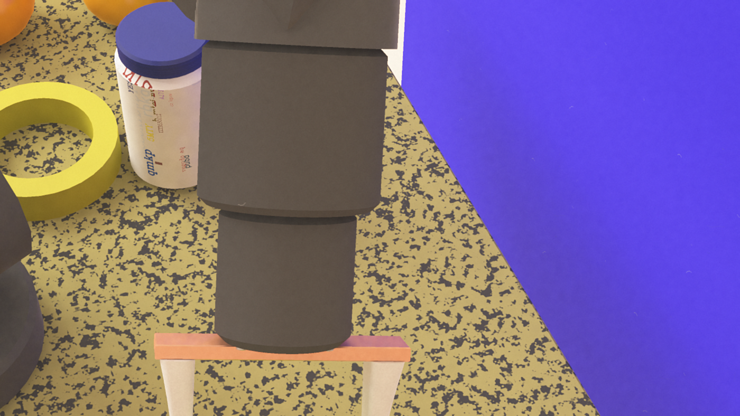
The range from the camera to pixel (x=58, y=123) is 38 inches.
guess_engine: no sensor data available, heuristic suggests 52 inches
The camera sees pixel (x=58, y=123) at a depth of 38 inches.
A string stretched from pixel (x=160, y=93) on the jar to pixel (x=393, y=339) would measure 13 inches.
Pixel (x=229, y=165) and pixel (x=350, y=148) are 2 inches apart.
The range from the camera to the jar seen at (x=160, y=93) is 33 inches.
